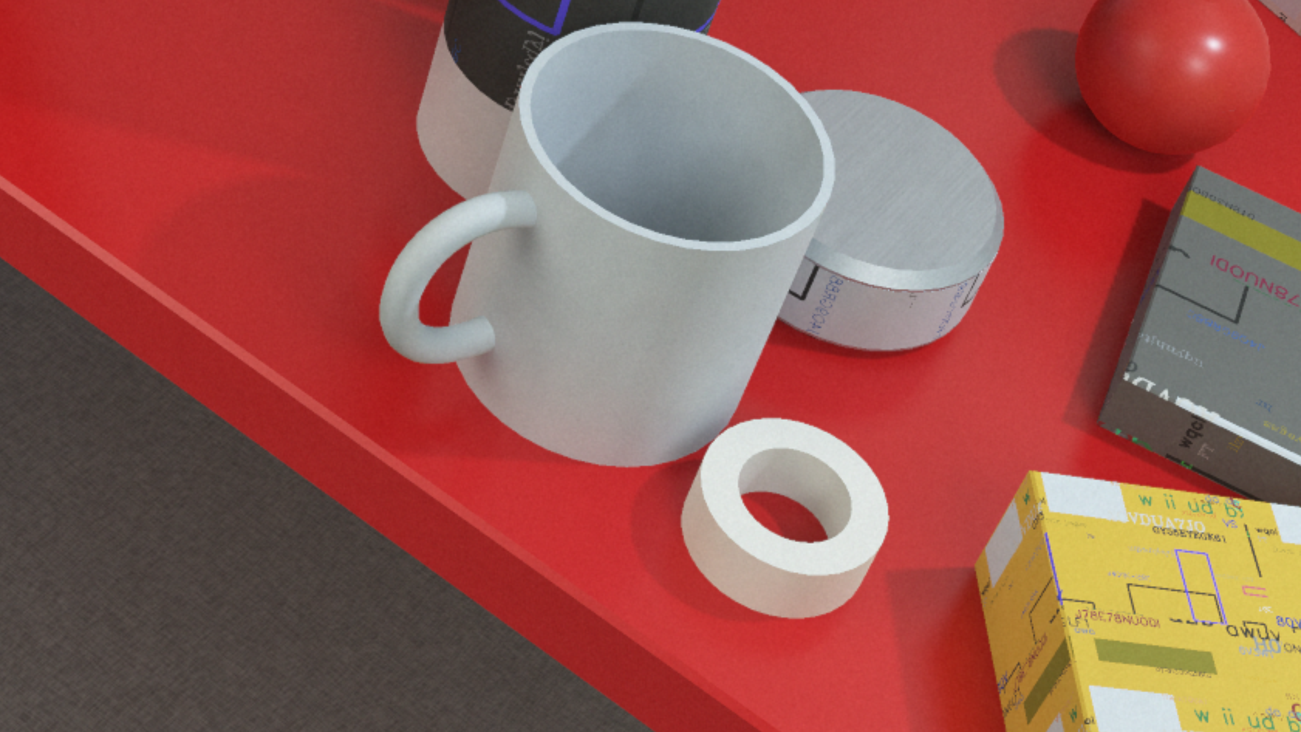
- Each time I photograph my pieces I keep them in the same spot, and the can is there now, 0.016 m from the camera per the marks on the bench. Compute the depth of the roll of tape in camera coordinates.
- About 0.631 m.
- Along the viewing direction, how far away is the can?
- Roughly 0.714 m. The 0.016 m figure must have the wrong number or unit.
